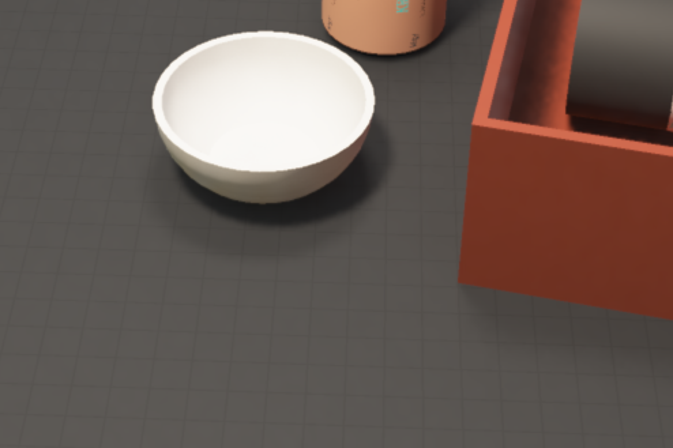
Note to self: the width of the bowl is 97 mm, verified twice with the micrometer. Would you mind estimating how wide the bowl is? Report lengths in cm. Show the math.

Physical span = 9.7 cm, as given
So the width is 9.7 cm.
